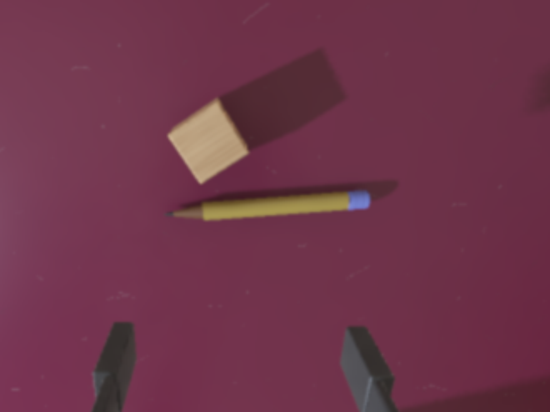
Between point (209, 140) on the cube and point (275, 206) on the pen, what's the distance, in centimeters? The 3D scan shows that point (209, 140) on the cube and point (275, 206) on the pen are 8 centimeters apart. 8
